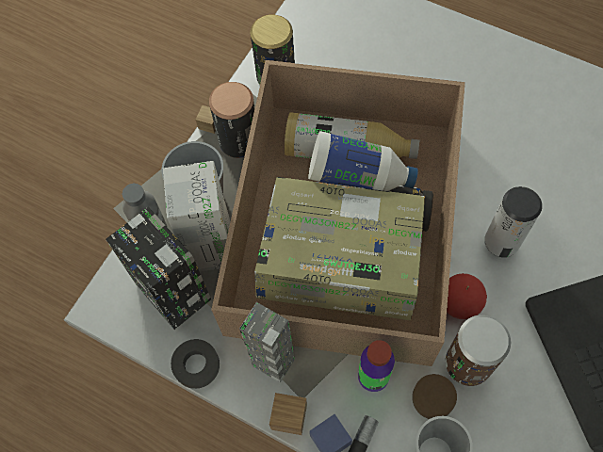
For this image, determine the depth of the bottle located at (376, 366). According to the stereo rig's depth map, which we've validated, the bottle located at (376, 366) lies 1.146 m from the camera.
1.146 m
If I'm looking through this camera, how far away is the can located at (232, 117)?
About 1.328 m
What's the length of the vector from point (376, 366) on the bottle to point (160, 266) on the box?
About 0.364 m
